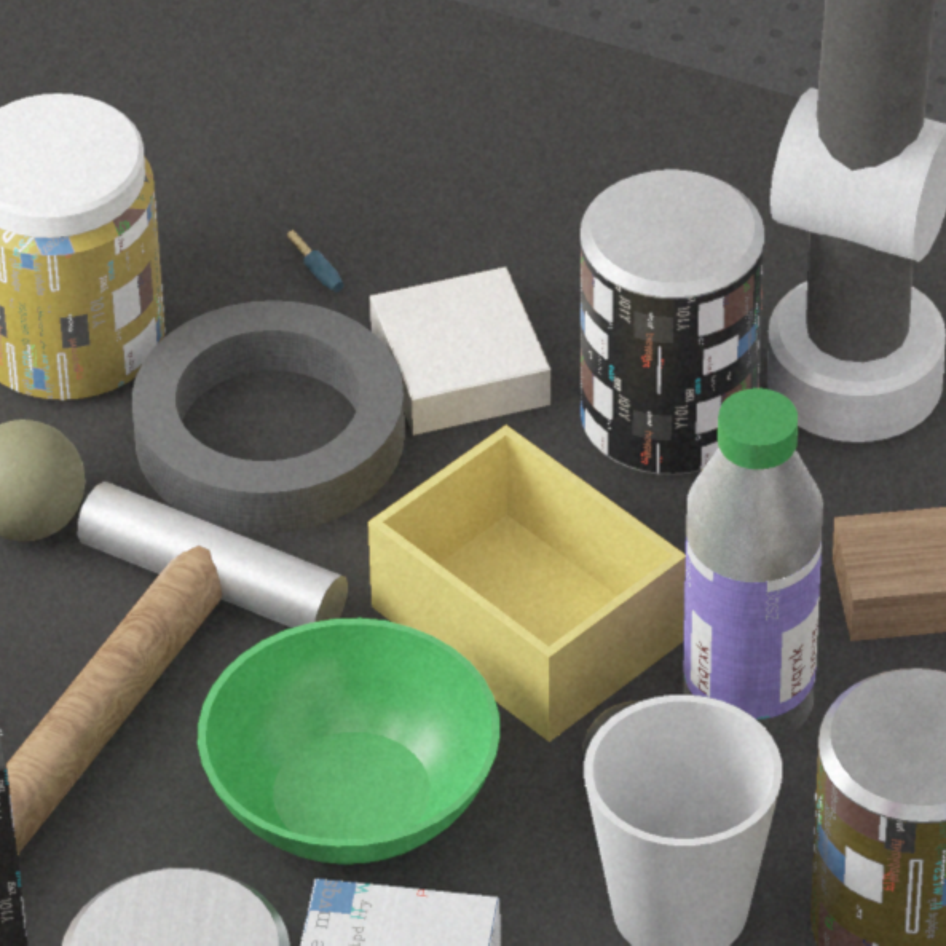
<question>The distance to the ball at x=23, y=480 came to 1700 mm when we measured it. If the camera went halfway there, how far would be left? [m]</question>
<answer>That would be 0.85 meters.</answer>
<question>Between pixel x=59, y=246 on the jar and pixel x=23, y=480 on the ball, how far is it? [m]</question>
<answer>I get 0.08 meters.</answer>
